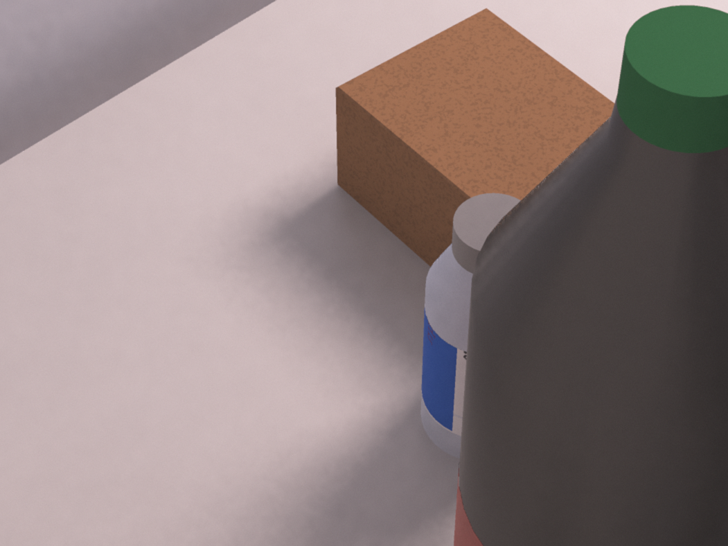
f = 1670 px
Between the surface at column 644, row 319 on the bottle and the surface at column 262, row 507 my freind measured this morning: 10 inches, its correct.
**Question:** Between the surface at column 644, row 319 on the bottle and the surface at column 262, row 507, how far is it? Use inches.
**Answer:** 10 inches.

